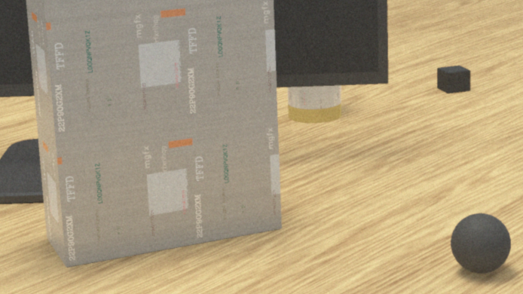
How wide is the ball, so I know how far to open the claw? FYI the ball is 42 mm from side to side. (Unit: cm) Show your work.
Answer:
True size ~ 4.2 cm (as stated)
Answer: 4.2 cm
